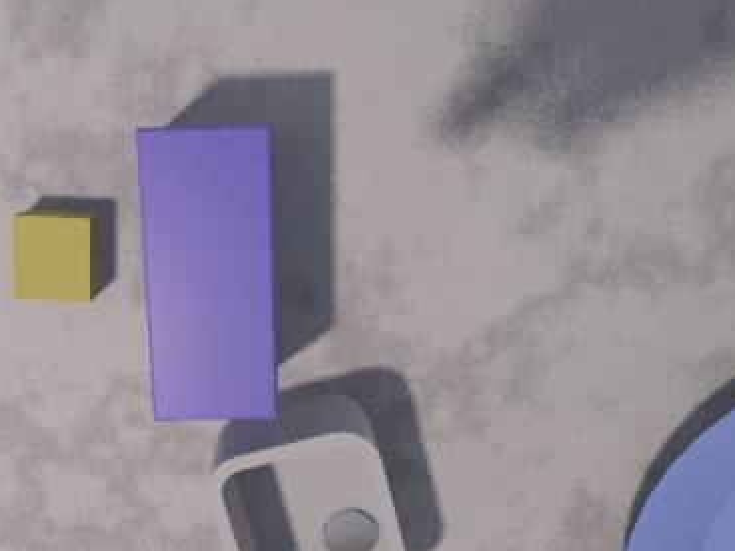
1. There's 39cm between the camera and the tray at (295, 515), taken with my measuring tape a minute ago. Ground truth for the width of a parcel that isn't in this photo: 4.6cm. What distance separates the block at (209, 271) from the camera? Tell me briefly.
The block at (209, 271) sits 28.9cm from the camera.
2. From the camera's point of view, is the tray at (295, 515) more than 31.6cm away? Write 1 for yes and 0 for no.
1
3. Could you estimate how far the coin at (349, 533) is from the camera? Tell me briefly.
Along the camera's viewing axis, the coin at (349, 533) is 39.4cm out.
